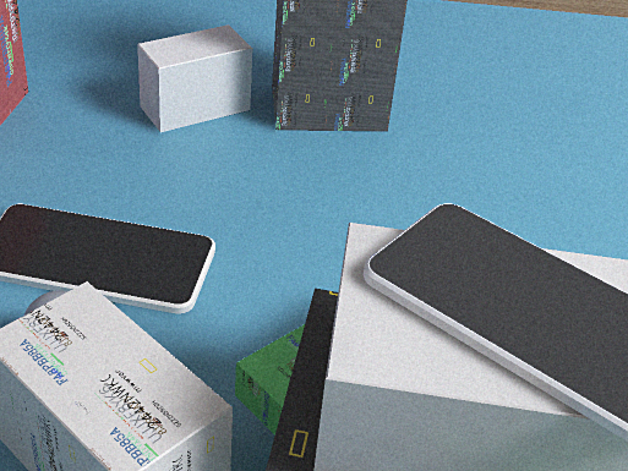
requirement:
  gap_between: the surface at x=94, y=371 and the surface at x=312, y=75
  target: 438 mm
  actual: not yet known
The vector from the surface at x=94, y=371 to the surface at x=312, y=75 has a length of 359 mm.
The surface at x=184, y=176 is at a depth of 728 mm.
